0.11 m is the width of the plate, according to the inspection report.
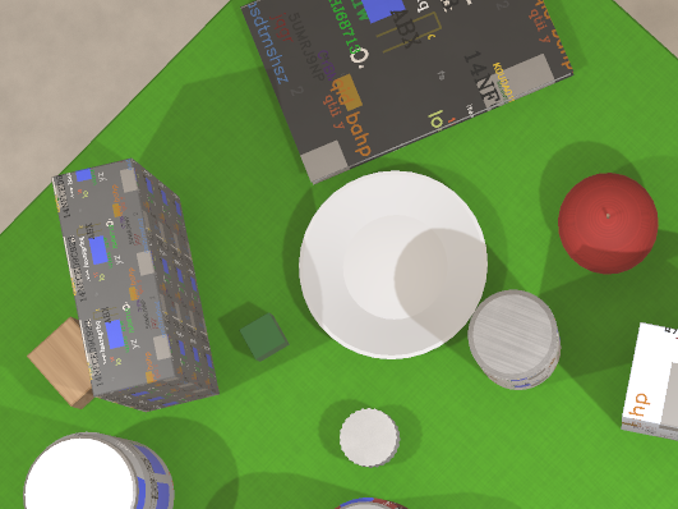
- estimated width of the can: 0.05 m.
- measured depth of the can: 1.34 m.
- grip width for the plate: 0.11 m.
